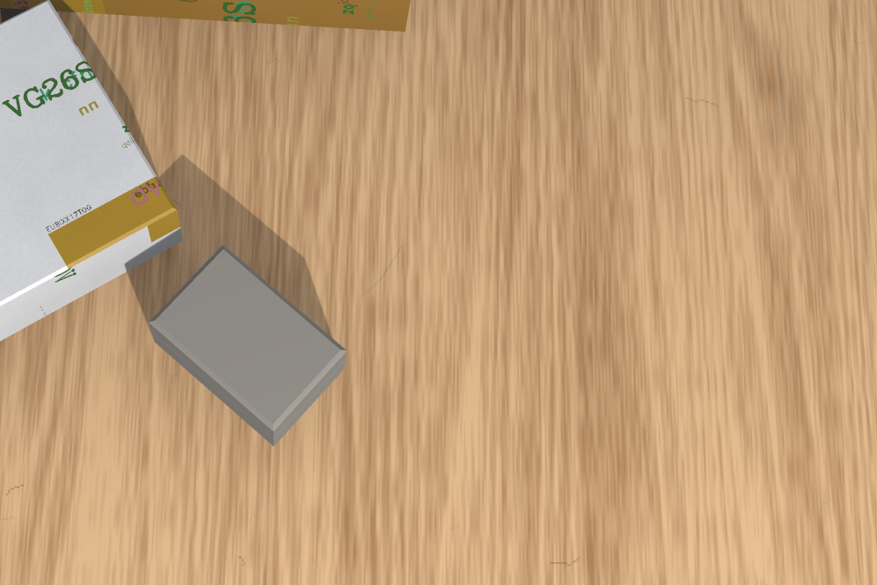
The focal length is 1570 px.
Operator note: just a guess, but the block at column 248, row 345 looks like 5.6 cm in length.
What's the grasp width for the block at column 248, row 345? Something like 3 cm.
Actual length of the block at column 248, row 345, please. It's about 4.5 cm long.
